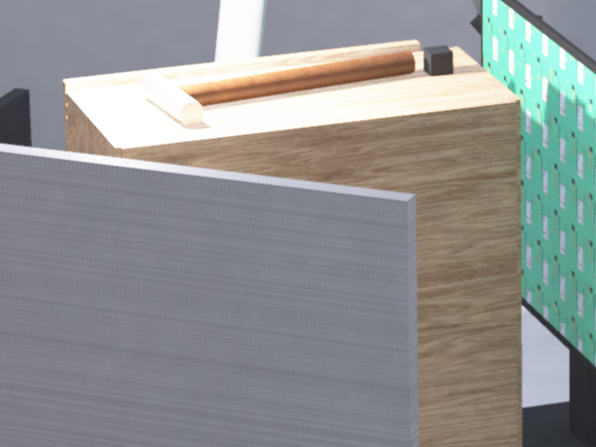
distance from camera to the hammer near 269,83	4.62 metres
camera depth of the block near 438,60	4.68 metres
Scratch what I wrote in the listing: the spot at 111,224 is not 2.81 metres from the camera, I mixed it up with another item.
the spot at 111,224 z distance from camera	4.07 metres
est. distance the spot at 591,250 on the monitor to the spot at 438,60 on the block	0.28 metres
